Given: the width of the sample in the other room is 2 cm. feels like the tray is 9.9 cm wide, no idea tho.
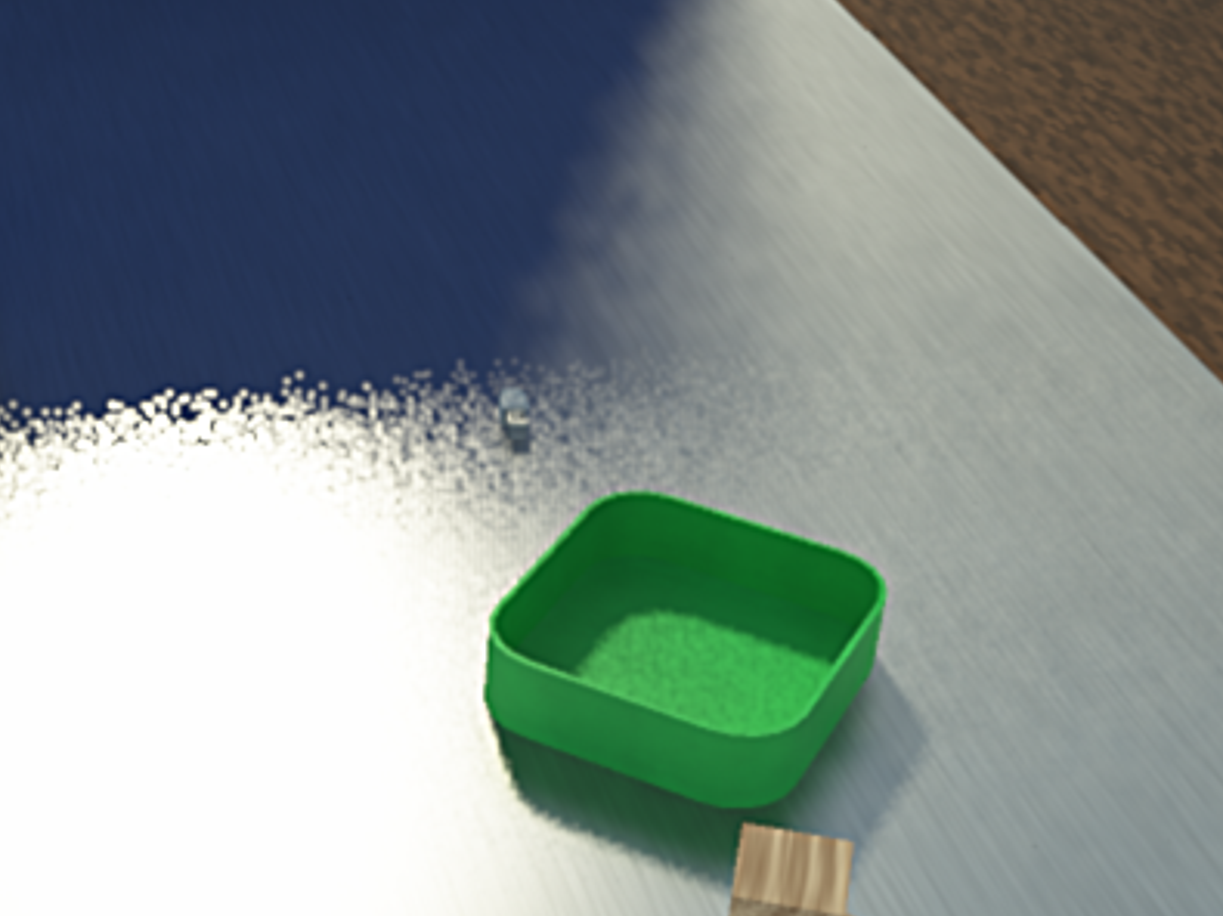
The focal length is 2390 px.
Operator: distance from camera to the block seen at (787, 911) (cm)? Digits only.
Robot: 69.3
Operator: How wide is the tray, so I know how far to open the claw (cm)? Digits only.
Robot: 12.9
